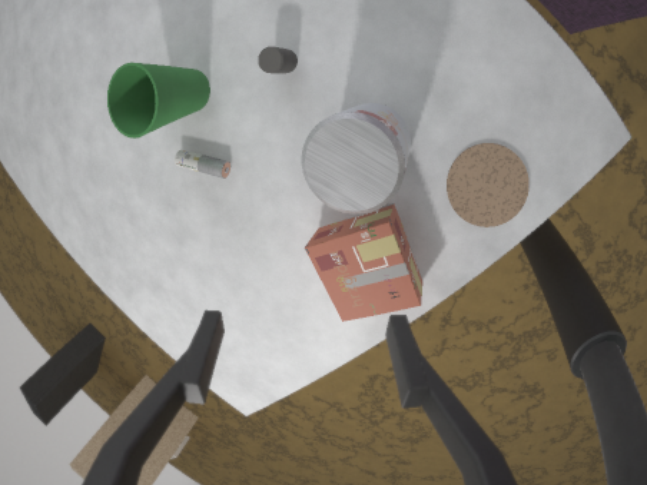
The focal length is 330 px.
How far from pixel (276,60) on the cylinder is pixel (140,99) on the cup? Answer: About 16 cm.
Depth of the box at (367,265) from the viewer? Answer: About 32.6 cm.
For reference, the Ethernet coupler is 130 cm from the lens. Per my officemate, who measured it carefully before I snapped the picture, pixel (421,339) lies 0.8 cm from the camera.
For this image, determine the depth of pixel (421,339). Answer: I think there's been a mix-up: it looks like 122 cm, not 0.8 cm.
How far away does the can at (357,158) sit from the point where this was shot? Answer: About 22 cm.
